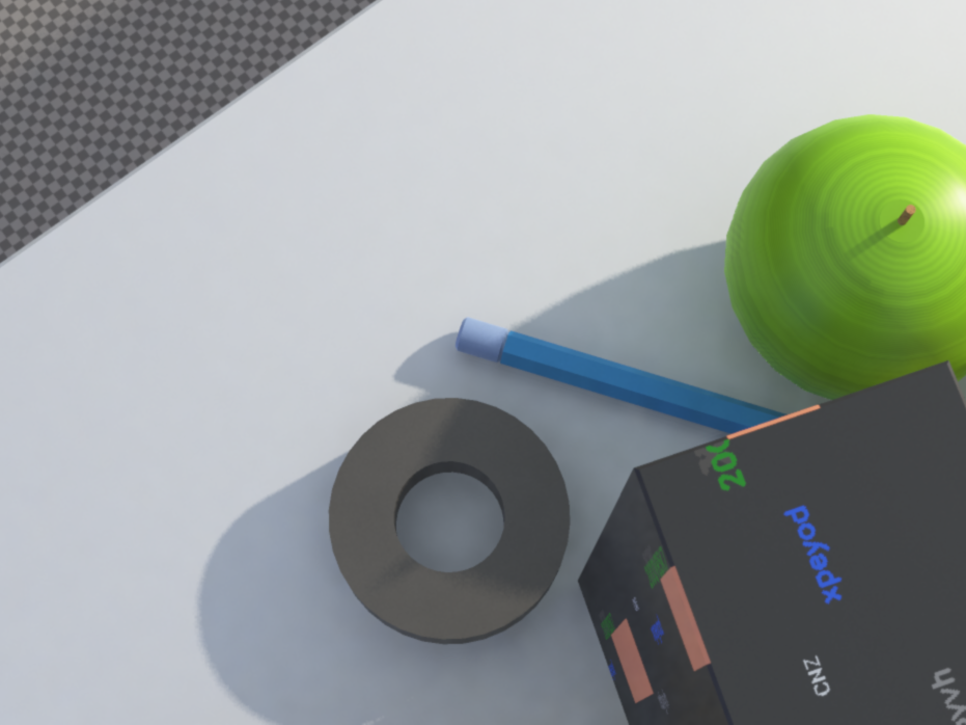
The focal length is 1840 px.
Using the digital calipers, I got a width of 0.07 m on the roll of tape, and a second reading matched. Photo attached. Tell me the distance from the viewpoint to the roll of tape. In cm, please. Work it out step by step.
True span = 7.0 cm (as stated)
Endpoints: (329, 520), (570, 520)
Span in the image = 570 - 329 = 241 px
Depth = focal length * true span / span in the image = 1840 * 7.0 / 241 = 53.4 cm
